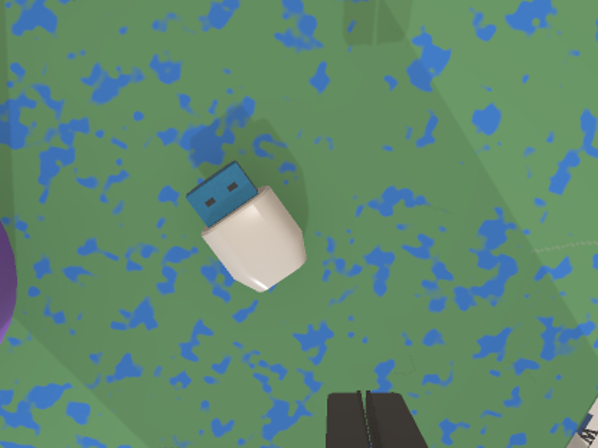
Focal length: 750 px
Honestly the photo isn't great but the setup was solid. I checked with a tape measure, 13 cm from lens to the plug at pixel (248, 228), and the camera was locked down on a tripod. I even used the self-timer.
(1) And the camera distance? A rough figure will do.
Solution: 13 cm
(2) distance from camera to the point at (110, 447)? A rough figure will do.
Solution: 15 cm
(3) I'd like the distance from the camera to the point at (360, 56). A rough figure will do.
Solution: 13 cm
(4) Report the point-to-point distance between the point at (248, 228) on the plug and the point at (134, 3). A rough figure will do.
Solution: 4 cm
